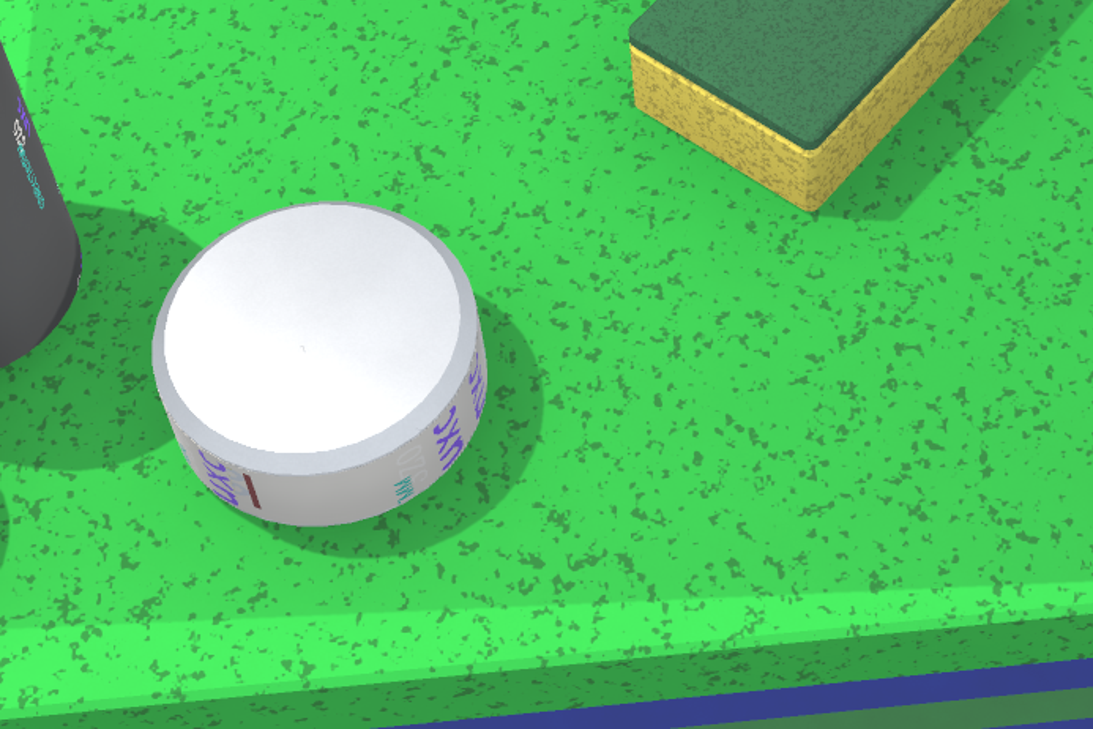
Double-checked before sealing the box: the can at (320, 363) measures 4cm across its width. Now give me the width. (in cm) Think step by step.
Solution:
Real size ≈ 4.0 cm (from the question)
No estimate is needed, so the answer is 4.0 cm.
